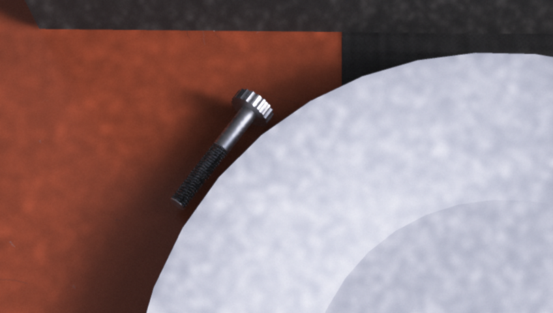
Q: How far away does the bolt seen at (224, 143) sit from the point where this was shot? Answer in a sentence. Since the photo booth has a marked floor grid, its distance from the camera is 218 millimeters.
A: Along the camera's viewing axis, the bolt seen at (224, 143) is 218 millimeters out.
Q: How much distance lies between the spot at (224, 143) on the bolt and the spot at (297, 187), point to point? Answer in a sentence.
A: The direct distance between the spot at (224, 143) on the bolt and the spot at (297, 187) works out to 26 millimeters.
